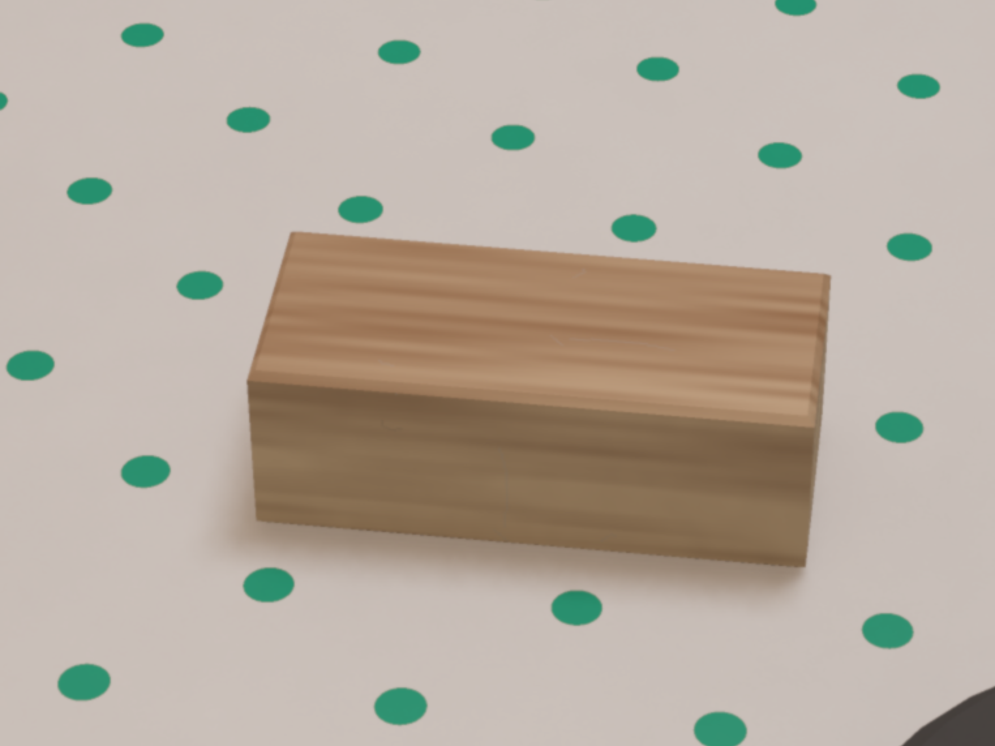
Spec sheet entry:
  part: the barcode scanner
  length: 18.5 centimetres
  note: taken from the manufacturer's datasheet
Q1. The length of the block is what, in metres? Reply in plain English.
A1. 0.09 m end to end.

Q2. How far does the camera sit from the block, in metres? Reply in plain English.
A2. 0.578 m, roughly.

